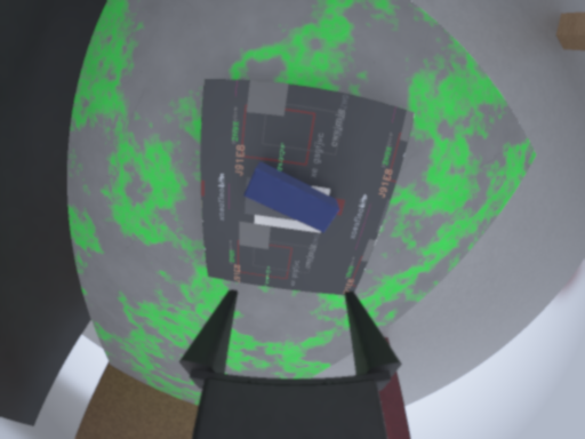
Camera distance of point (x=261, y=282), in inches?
10 inches
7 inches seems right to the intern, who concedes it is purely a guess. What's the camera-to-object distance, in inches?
10 inches
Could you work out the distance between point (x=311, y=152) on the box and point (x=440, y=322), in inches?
89 inches
